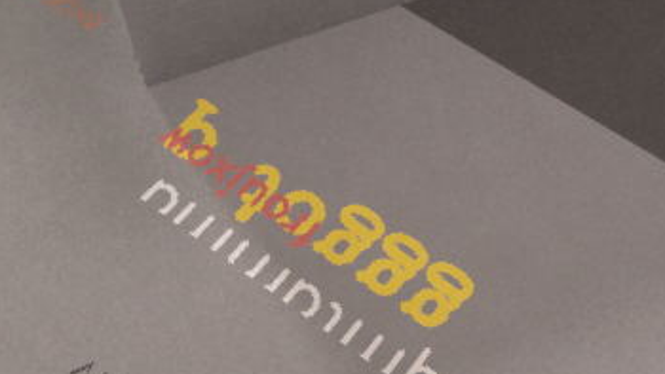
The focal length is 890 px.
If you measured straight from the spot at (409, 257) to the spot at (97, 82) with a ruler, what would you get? 12.8 centimeters.
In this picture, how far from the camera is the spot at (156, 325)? 27.8 centimeters.
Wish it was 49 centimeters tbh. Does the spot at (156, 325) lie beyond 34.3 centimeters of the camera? No.
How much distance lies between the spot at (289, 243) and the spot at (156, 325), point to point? 4.8 centimeters.
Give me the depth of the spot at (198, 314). 27.9 centimeters.
